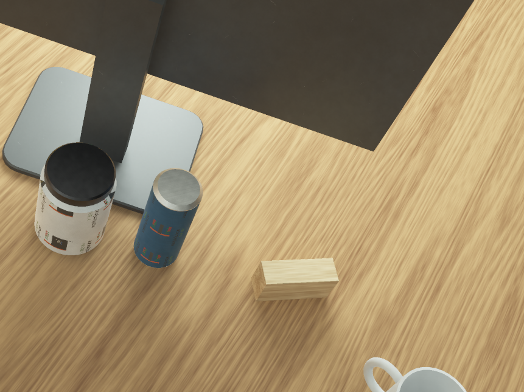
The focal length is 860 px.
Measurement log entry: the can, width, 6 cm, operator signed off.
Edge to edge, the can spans 6 cm.
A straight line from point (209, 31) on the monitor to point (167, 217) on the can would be 23 cm long.
